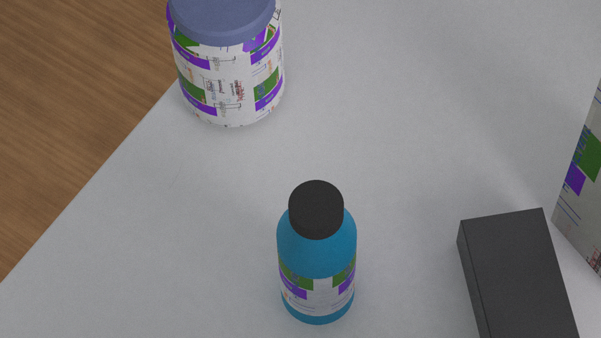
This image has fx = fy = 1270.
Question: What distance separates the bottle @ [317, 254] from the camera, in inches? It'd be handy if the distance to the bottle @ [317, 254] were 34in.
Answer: ~27.2in.

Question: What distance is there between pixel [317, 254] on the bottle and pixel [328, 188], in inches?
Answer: ~1.5in.

